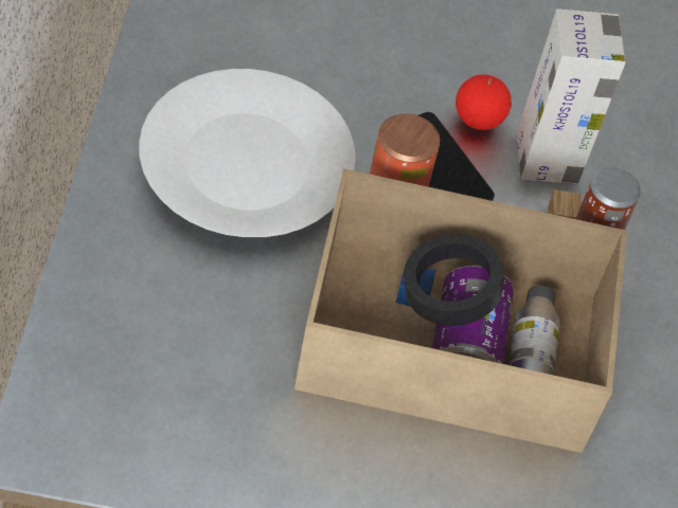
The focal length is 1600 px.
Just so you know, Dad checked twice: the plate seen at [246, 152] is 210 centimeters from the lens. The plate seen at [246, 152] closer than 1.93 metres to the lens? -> no
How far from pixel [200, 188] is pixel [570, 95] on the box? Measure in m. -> 0.49
